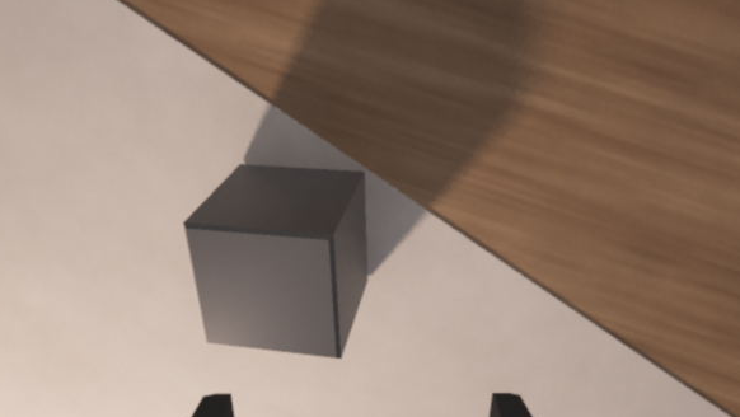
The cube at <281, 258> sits 171 millimetres from the camera.
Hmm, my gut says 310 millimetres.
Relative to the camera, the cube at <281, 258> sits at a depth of 171 millimetres.
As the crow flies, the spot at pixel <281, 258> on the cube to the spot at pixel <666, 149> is 124 millimetres.
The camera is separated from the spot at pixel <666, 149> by 182 millimetres.
